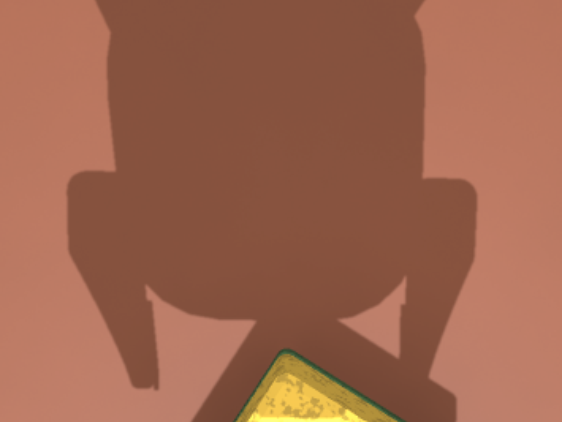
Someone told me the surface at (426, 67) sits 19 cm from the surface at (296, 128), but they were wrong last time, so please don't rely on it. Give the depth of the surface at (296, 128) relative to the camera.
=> approximately 19 cm
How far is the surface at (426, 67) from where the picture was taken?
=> approximately 18.9 cm
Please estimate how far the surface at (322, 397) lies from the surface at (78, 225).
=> approximately 8.1 cm
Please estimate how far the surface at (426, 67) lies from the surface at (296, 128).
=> approximately 3.8 cm
